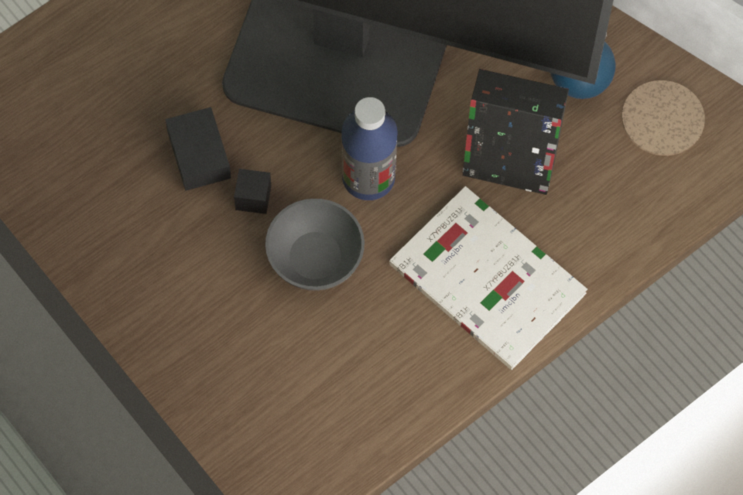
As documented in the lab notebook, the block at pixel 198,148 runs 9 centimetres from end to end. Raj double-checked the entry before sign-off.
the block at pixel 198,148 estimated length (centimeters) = 9
